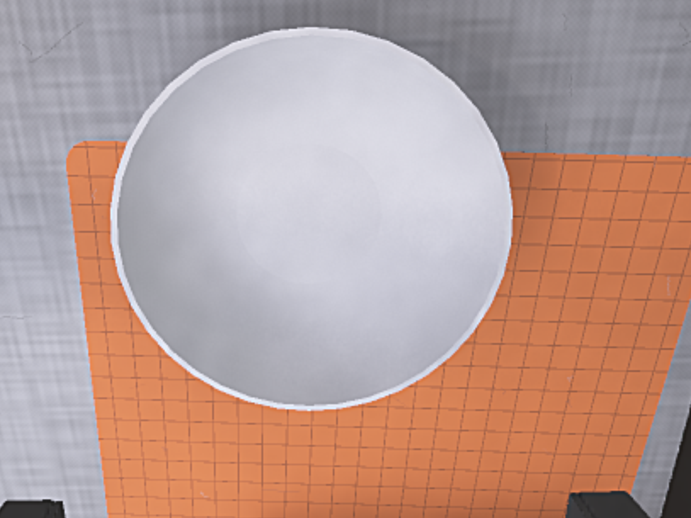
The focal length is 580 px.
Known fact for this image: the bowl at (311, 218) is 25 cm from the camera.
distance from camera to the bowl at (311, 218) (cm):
25
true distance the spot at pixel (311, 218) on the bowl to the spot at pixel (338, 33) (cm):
8.1
